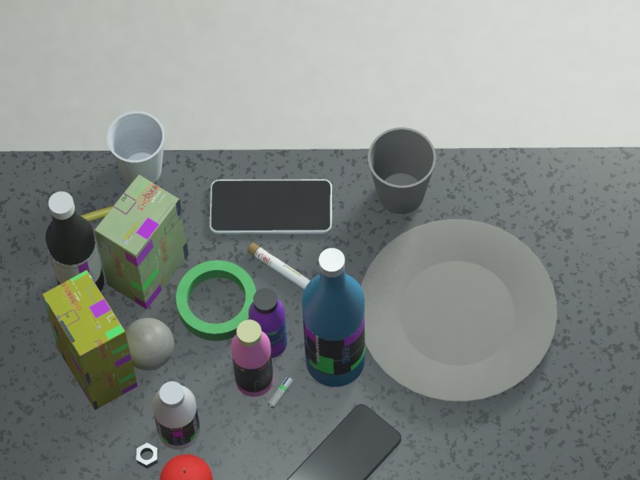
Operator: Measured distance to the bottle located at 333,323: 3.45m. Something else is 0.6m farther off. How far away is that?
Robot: 4.05m
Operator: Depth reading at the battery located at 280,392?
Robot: about 3.64m
